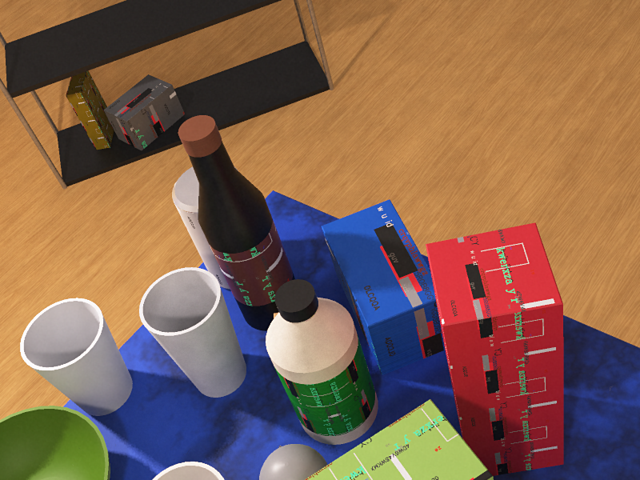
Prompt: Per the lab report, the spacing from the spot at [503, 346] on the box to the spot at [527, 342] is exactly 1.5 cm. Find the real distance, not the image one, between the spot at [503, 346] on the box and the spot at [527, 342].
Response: 1.5 cm

